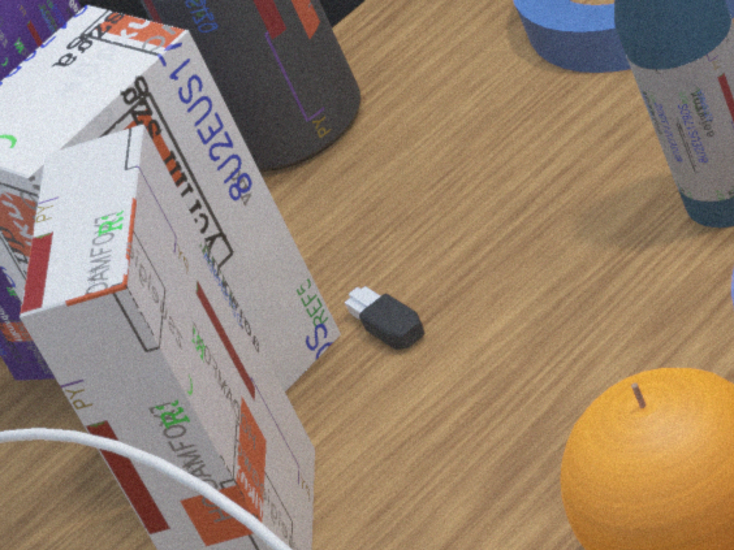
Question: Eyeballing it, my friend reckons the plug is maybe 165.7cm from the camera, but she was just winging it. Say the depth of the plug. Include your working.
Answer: True size ~ 1.8 cm
Edges: (372, 335), (396, 299)
Size in the image = sqrt((396 - 372)**2 + (335 - 299)**2) = 43 px
Focal length ~ 2830 px
Distance = focal length * true size / size in the image = 2830 * 1.8 / 43 = 118.5 cm
